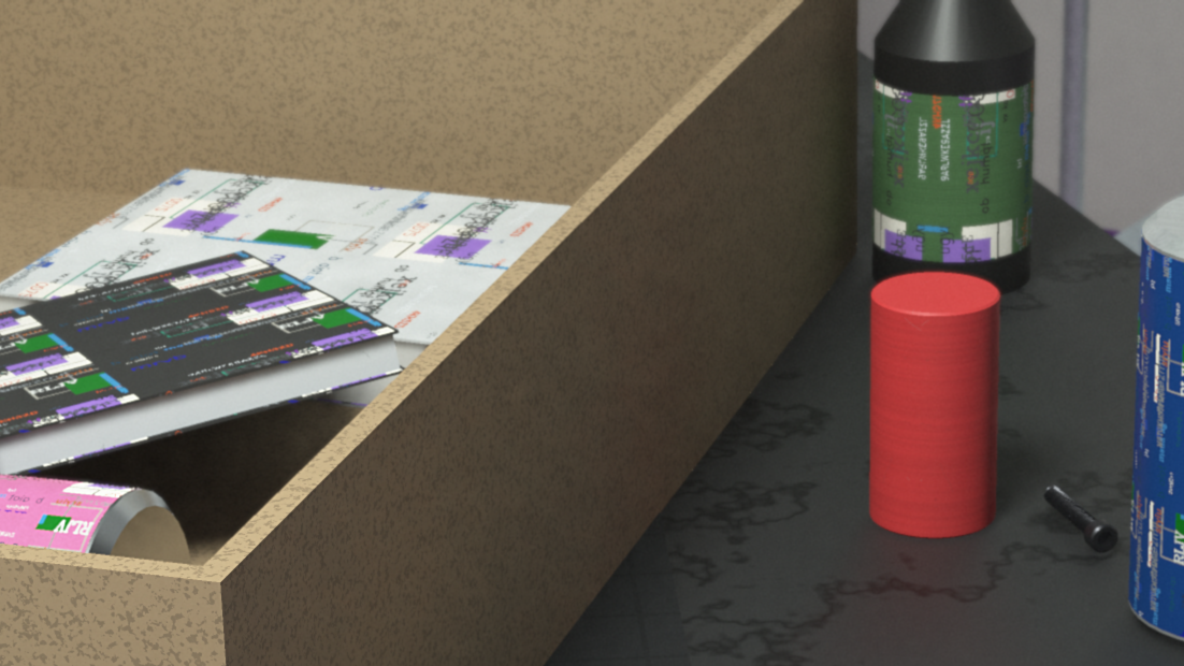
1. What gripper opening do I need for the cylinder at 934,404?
Roughly 3.9 cm.
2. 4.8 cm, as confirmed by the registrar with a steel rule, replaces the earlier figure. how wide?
4.8 cm wide.
